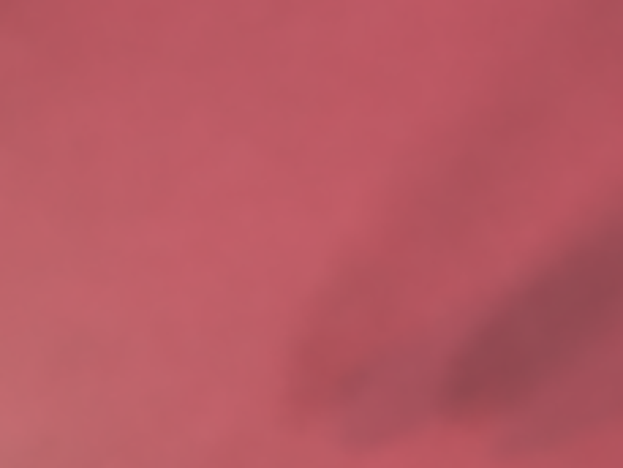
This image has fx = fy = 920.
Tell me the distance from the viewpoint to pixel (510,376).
Its depth is about 17.5 cm.
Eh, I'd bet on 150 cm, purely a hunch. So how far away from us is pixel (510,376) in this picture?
Somewhere near 17.5 cm.
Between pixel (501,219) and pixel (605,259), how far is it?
Straight line: 2.1 cm.
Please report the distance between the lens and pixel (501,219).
I'd estimate 16.9 cm.
